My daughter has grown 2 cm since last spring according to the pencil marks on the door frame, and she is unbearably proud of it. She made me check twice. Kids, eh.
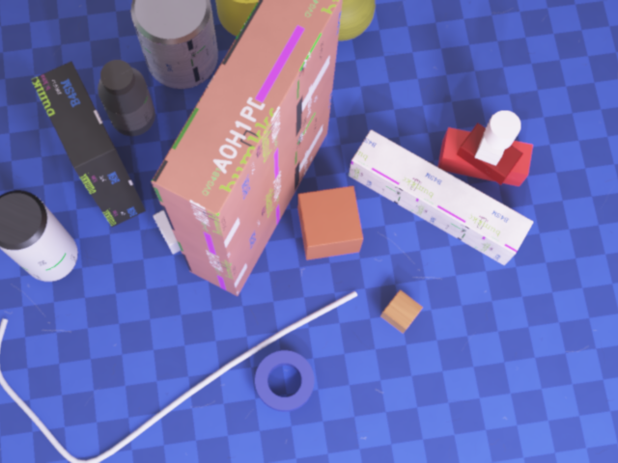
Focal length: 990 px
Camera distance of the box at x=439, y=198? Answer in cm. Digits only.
93

